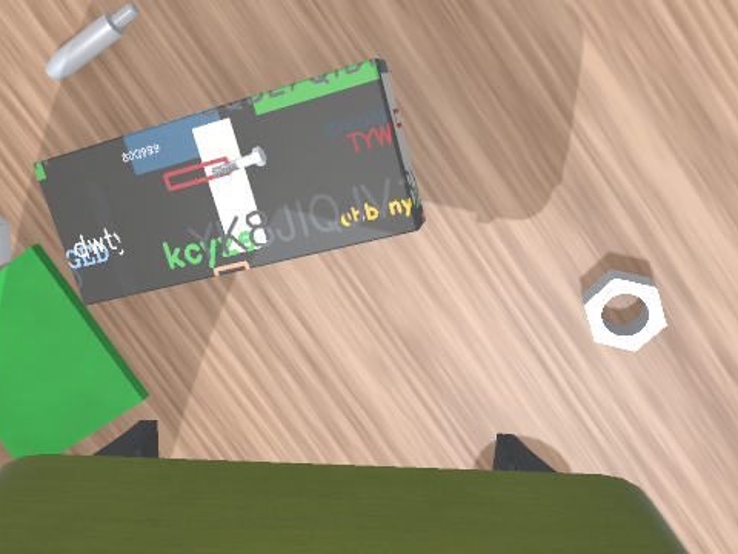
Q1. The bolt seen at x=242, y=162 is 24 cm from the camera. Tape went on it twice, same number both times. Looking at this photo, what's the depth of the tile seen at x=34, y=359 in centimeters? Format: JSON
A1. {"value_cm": 30.9}

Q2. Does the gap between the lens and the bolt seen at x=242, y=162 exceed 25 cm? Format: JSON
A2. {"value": false}

